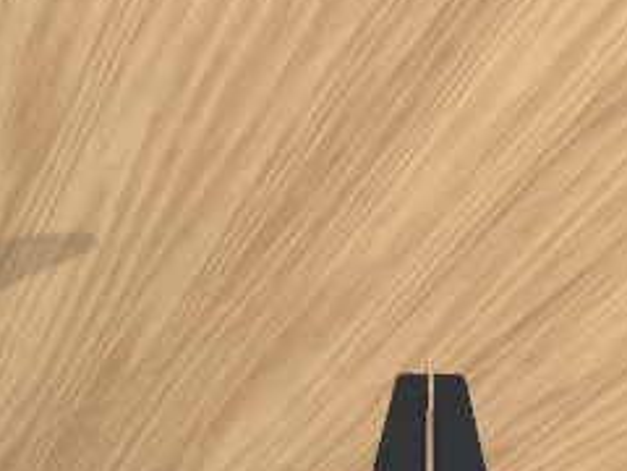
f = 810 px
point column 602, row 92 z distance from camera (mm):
180
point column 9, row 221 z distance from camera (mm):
225
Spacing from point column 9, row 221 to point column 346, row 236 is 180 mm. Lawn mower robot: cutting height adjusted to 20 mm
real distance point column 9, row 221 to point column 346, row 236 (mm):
180
